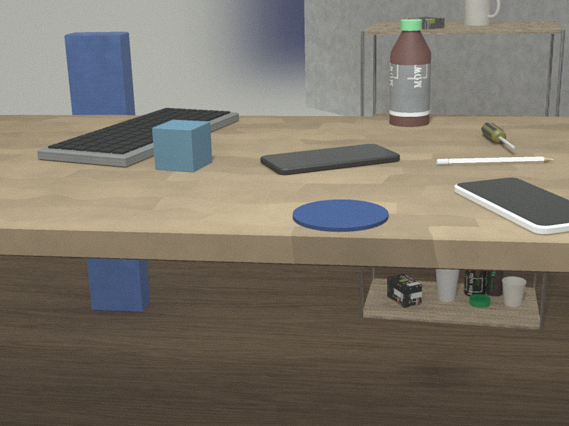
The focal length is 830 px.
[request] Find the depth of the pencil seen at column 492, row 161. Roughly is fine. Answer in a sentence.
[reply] Measured from the camera, the pencil seen at column 492, row 161 is 95 centimetres away.
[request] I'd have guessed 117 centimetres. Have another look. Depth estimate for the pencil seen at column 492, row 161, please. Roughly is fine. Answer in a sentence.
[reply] Seen from the camera, the pencil seen at column 492, row 161 lies at a depth of 95 centimetres.
